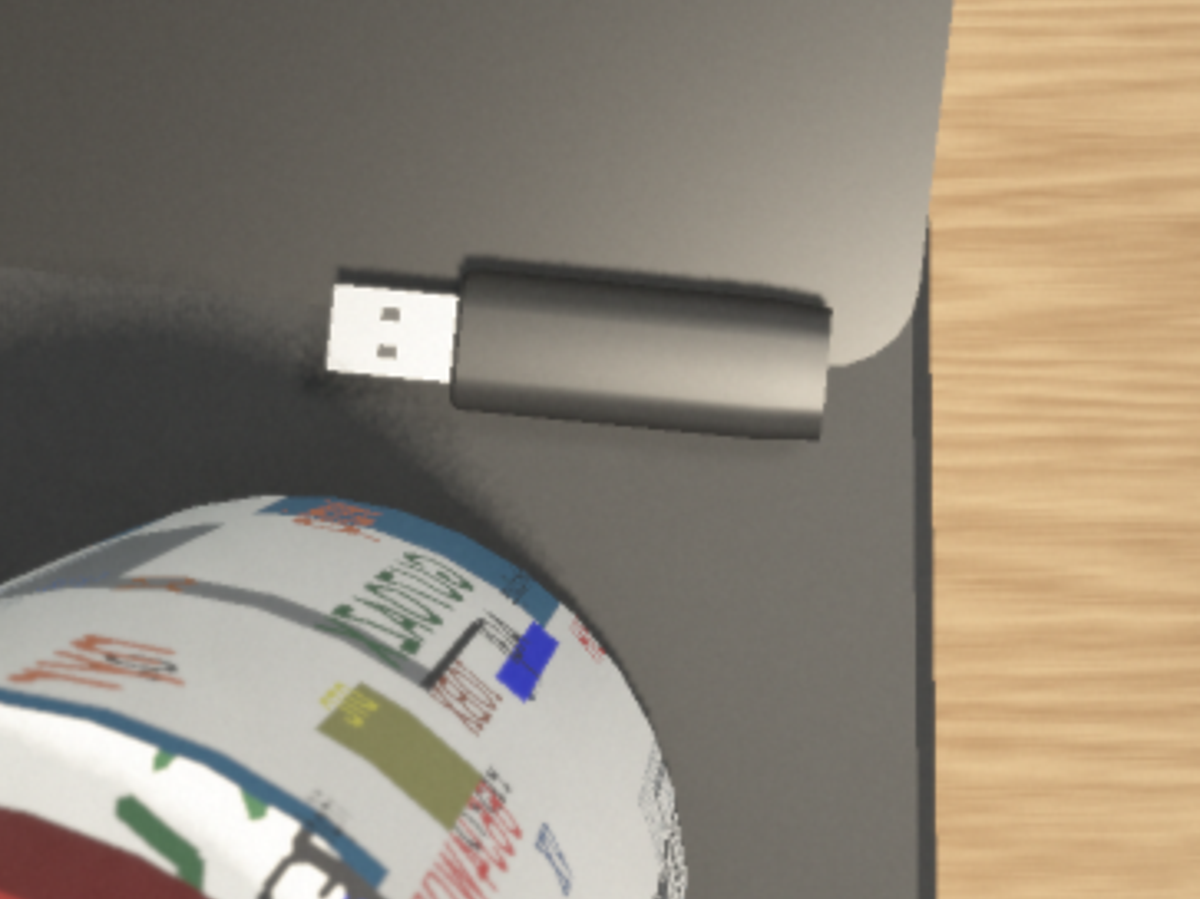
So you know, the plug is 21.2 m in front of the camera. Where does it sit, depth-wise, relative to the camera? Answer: That 21.2 m doesn't fit this picture. I'd estimate 21.2 centimeters.
